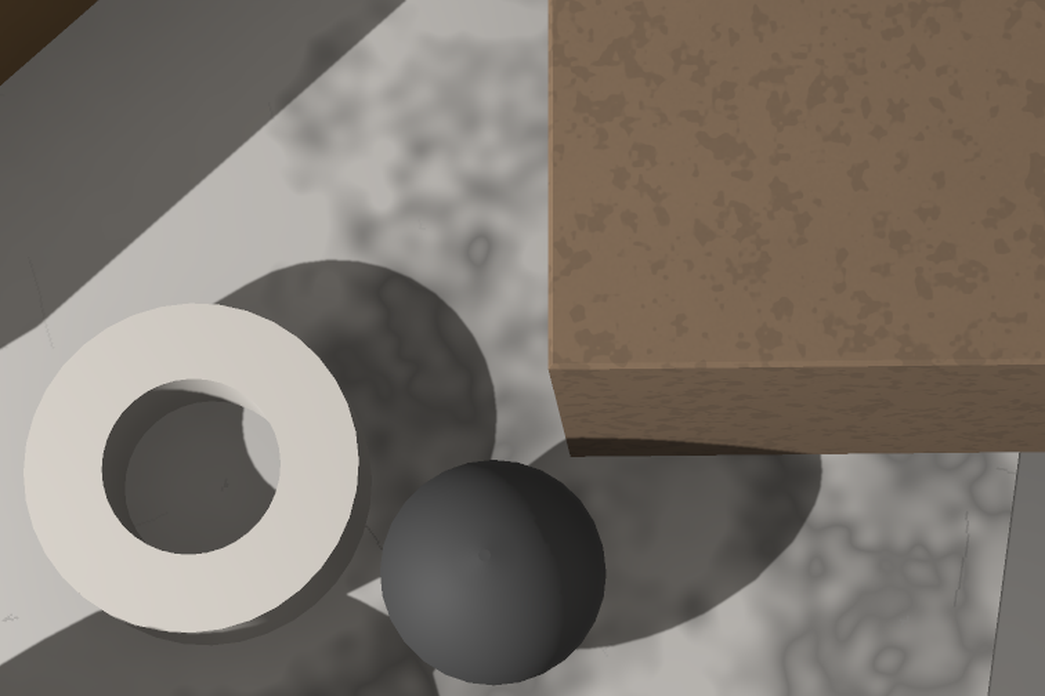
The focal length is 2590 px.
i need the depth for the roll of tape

18.3 inches

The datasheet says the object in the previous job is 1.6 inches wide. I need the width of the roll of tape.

2.4 inches

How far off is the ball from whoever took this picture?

17.3 inches

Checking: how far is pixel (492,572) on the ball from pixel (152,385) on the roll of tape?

3 inches

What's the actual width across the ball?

1.5 inches

